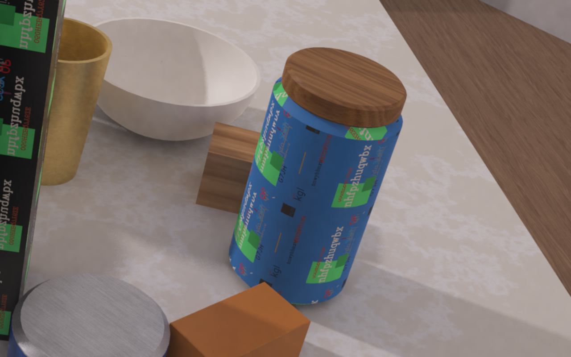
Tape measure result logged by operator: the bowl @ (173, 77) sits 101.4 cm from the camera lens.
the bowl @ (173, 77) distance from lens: 101.4 cm.
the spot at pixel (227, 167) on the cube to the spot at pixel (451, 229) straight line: 23.7 cm.
